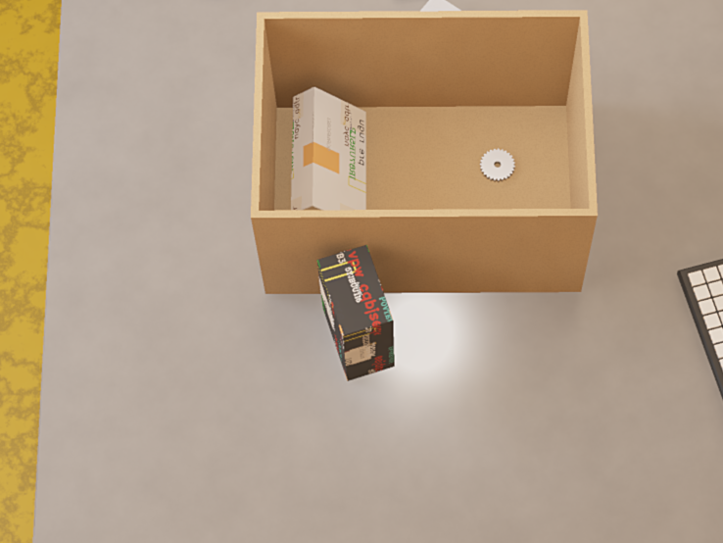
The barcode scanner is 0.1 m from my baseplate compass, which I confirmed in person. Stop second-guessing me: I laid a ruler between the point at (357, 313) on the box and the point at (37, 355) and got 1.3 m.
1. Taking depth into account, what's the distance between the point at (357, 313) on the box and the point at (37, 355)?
1.3 m
